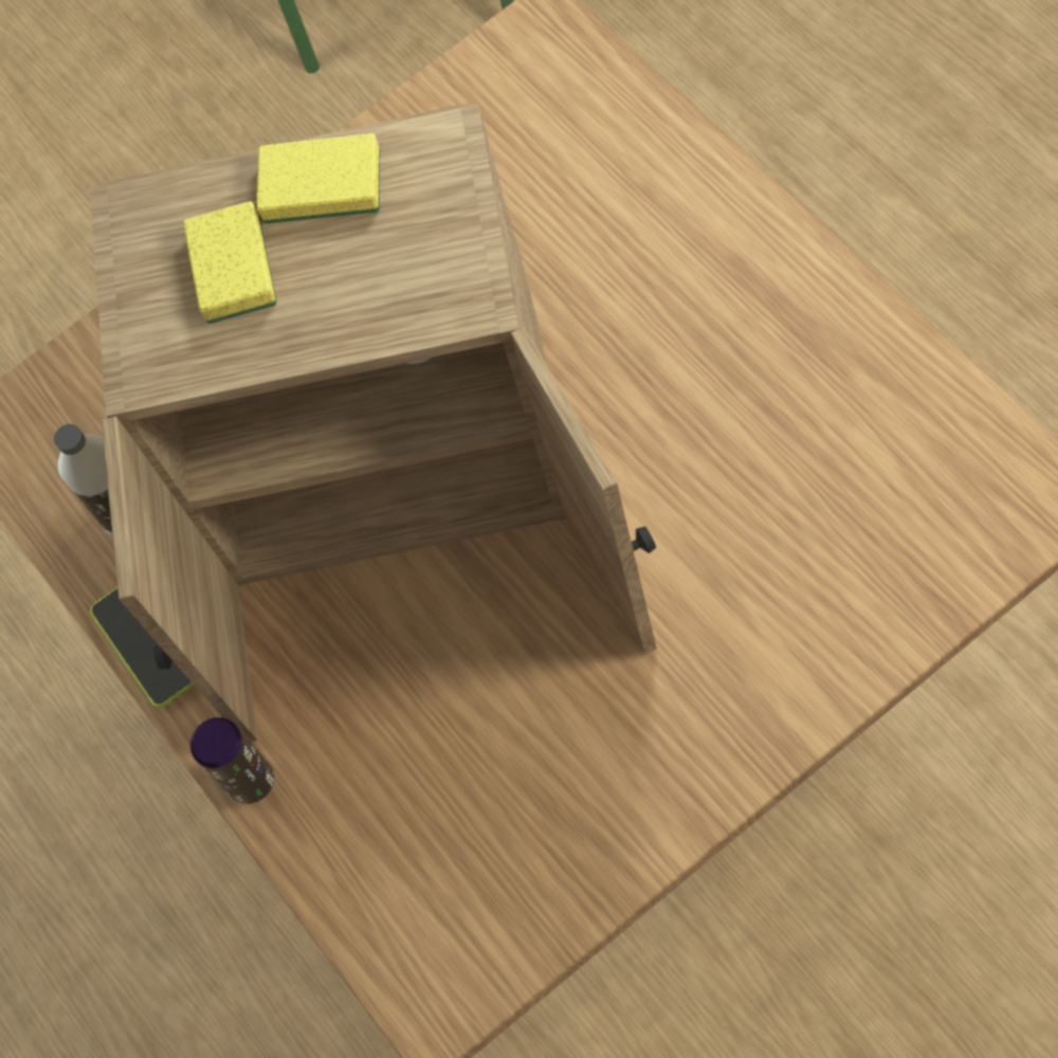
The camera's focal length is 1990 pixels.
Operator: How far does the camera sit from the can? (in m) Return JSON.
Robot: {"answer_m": 2}
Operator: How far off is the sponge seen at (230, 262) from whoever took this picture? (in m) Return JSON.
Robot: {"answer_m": 1.8}
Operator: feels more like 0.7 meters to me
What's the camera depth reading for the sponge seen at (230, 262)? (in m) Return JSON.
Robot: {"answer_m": 1.8}
